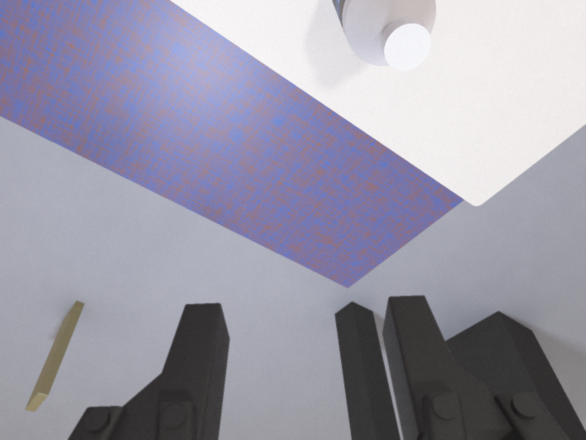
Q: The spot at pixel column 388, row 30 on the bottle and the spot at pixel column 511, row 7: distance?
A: Approximately 0.24 m
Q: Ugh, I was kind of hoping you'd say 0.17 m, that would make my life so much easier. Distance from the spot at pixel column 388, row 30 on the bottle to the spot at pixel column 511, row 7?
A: Approximately 0.24 m
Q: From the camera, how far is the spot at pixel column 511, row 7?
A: Approximately 0.42 m
